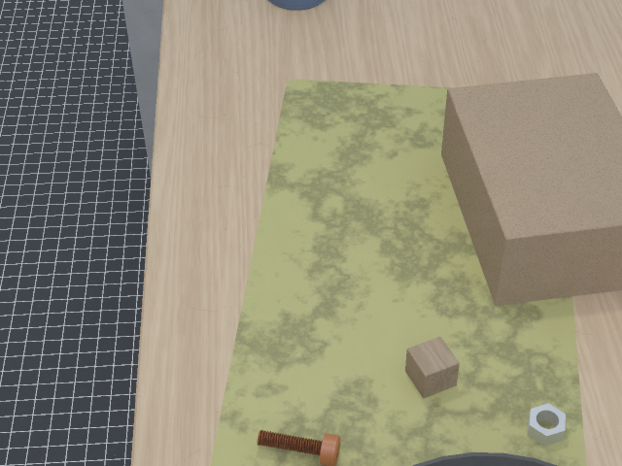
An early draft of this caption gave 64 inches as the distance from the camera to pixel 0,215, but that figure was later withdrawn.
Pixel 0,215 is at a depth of 87 inches.
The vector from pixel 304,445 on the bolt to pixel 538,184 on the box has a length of 11.3 inches.
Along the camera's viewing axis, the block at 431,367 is 32.2 inches out.
